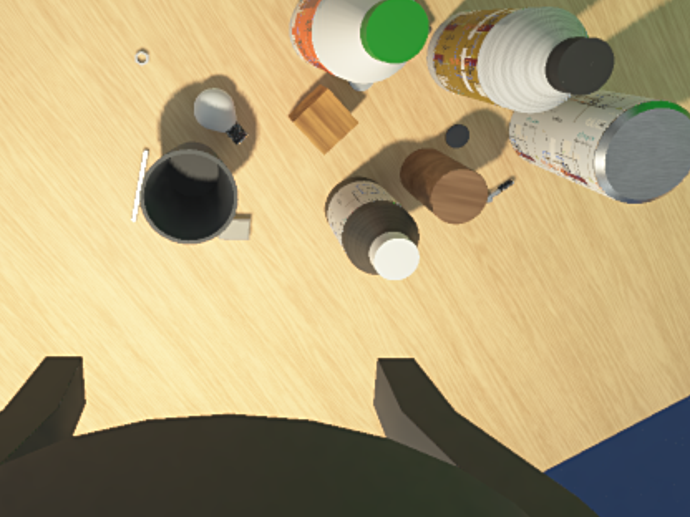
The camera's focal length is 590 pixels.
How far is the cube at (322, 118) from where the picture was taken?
Roughly 44 cm from the viewpoint.
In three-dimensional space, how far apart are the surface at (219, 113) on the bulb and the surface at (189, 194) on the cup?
It's about 8 cm.
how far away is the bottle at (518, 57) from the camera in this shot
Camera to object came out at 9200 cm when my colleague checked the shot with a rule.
It looks closer to 36 cm, so I'd double-check that 9200 cm.
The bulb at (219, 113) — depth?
Roughly 43 cm.
